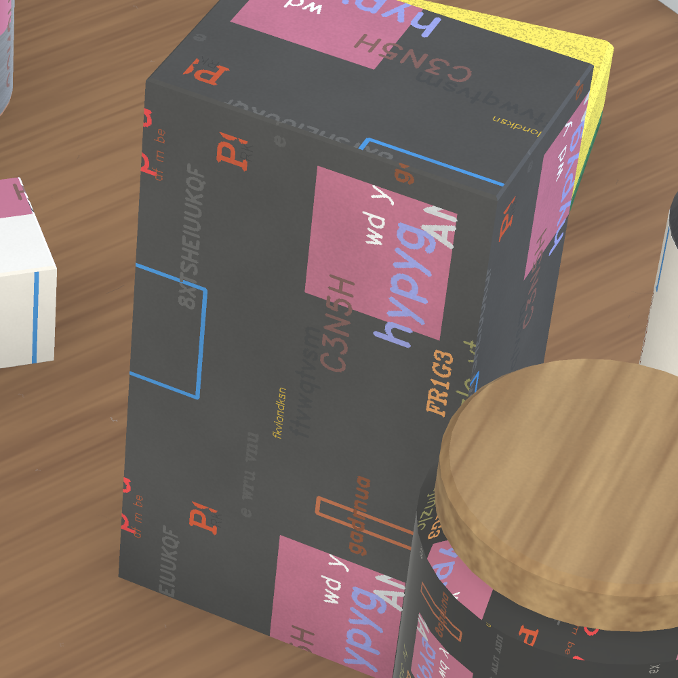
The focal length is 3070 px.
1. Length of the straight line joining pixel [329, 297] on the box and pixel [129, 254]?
~0.219 metres.
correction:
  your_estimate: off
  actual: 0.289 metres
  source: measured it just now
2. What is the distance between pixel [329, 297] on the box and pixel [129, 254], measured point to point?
0.289 metres.
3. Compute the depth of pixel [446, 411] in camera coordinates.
~1.032 metres.
